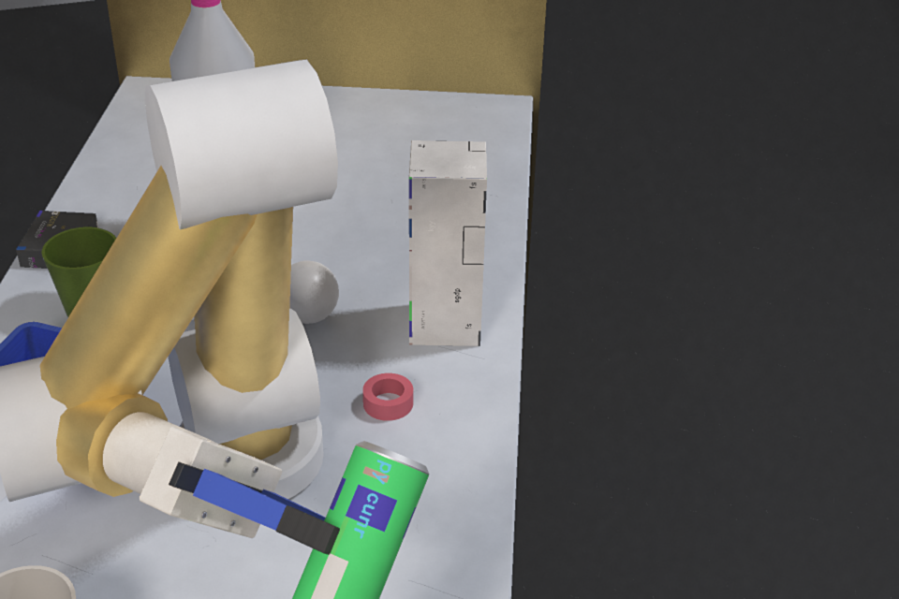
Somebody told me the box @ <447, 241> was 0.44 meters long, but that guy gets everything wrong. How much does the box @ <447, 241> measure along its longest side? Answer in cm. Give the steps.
Distance from the camera ≈ 128.0 cm
Endpoints: (448, 141), (448, 344)
Size in the image = 344 - 141 = 203 px
Focal length ≈ 1260 px
Physical size = distance from the camera * size in the image / focal length = 128.0 * 203 / 1260 = 20.6 cm
